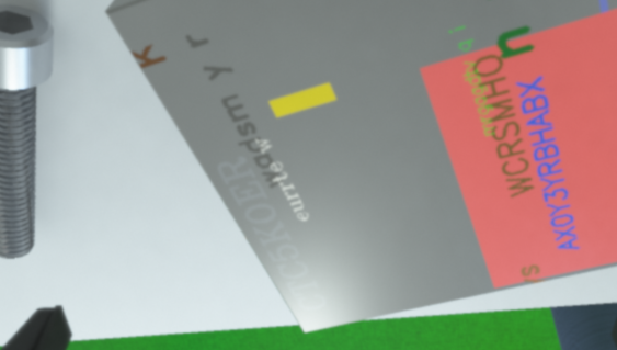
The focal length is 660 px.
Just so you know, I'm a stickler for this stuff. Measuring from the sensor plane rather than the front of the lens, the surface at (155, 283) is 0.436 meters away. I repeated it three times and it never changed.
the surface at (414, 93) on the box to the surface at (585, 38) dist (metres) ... 0.053
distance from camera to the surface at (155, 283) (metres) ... 0.436
